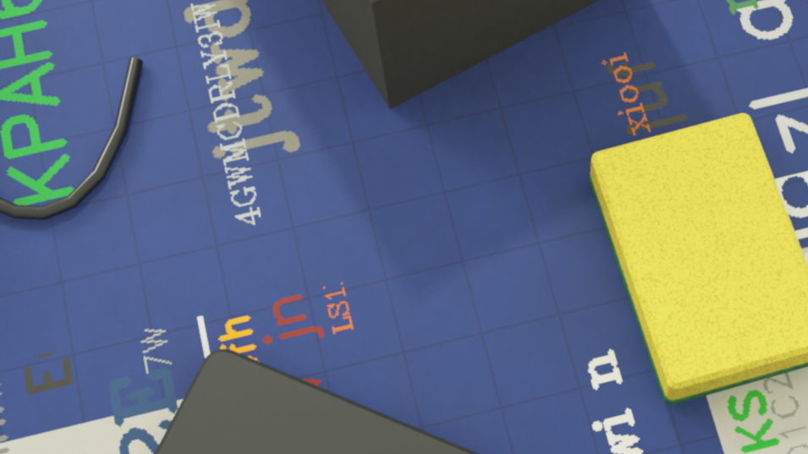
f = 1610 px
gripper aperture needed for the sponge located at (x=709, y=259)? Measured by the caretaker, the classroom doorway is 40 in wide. 2.9 in.
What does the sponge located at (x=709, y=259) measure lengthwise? 4.3 in.
